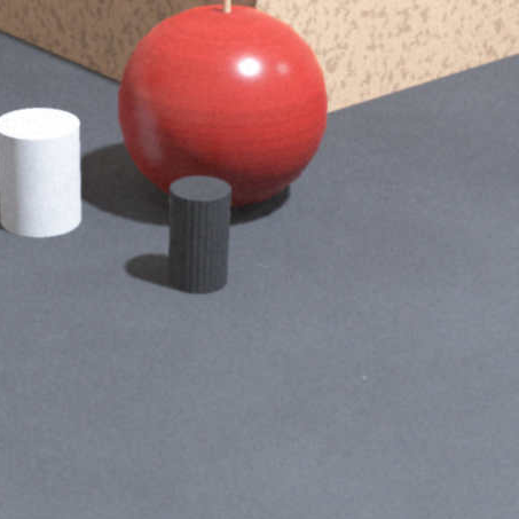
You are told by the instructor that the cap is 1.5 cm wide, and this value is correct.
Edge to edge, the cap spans 1.5 cm.
